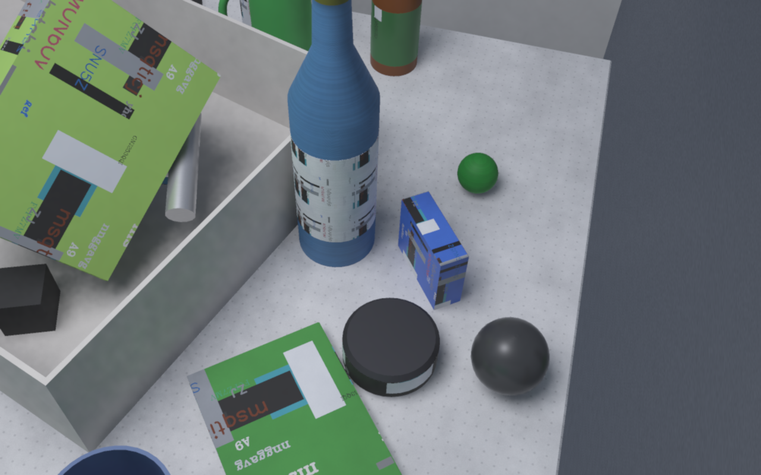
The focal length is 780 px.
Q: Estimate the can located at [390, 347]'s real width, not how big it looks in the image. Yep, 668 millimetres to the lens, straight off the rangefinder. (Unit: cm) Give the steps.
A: Depth = 66.8 cm (given)
Edge pixels: (342, 347), (439, 347)
Size in the image = 439 - 342 = 97 px
Actual size = depth · size in the image / focal length = 66.8 · 97 / 780 = 8.3 cm
